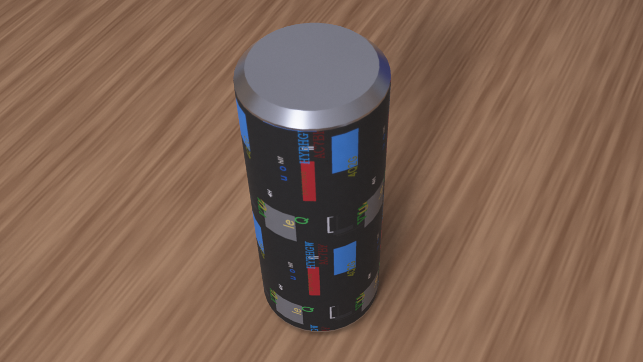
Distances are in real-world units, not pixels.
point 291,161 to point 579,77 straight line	25.9 cm
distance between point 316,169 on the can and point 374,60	4.1 cm
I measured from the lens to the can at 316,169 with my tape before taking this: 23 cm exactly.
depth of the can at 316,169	23 cm
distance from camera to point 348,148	22.7 cm
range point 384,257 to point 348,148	11.7 cm
